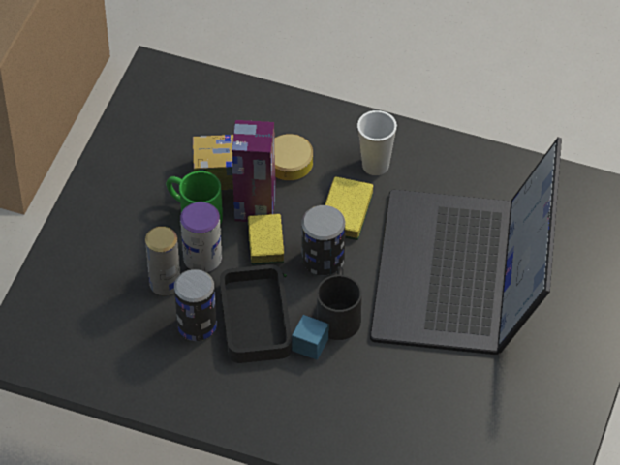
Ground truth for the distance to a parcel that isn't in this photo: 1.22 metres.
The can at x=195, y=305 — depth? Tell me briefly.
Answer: The depth of the can at x=195, y=305 is 3.77 metres.
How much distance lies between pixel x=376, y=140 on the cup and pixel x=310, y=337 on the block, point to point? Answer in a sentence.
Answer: The 3D distance between pixel x=376, y=140 on the cup and pixel x=310, y=337 on the block comes to 0.39 metres.
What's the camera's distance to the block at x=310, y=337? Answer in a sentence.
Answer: The distance from the camera to the block at x=310, y=337 is 3.8 metres.
